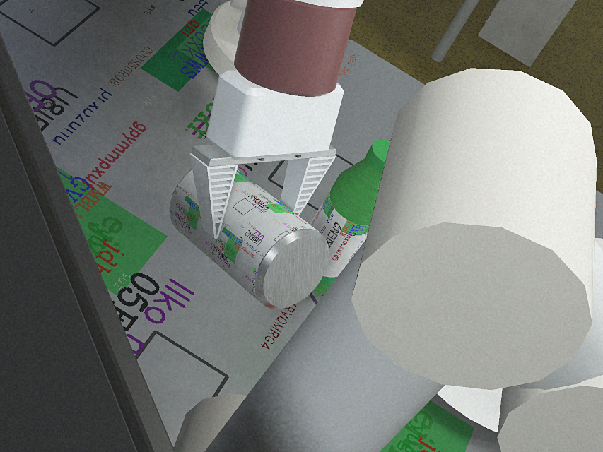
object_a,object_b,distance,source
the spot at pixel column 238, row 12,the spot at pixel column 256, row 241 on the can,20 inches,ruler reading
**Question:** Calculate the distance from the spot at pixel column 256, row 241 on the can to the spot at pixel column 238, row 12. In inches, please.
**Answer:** 20 inches

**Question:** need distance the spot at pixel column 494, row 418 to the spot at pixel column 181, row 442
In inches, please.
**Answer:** approx. 15.3 inches

